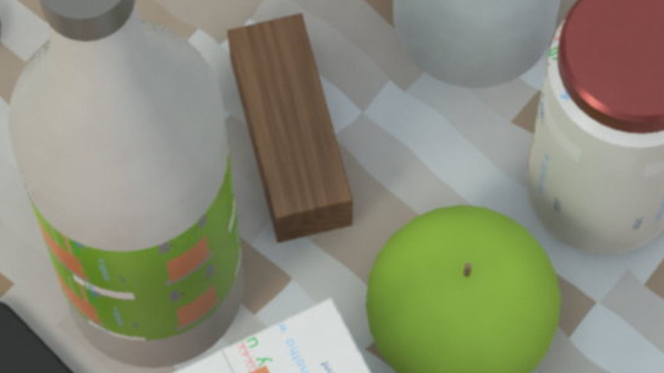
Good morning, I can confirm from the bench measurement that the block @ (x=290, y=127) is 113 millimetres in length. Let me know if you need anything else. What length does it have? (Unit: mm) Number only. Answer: 113
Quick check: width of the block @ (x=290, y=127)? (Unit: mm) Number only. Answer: 41
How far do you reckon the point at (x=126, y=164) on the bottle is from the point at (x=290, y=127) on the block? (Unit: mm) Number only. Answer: 246
